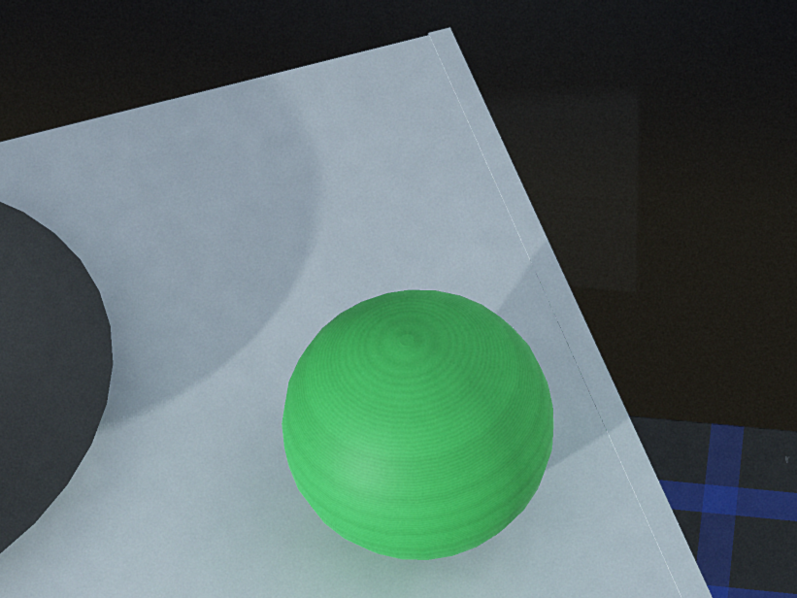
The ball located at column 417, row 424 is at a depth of 43.8 cm.
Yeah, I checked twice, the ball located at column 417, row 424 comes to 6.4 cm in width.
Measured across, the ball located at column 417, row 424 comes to 6.4 cm.
